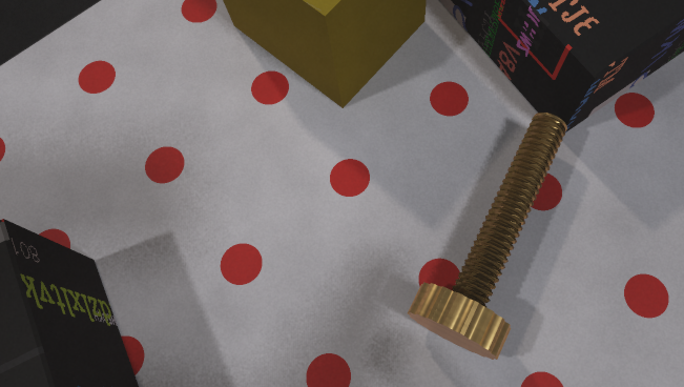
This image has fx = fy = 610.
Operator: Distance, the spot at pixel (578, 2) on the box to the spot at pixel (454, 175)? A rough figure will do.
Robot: 7 centimetres
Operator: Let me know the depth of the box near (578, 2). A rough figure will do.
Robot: 18 centimetres
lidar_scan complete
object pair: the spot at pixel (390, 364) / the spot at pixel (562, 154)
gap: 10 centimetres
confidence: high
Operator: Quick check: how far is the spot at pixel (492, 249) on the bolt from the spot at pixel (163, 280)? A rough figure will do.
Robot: 12 centimetres
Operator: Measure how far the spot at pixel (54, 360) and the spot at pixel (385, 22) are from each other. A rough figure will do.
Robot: 15 centimetres
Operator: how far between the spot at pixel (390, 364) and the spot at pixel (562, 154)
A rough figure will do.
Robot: 10 centimetres
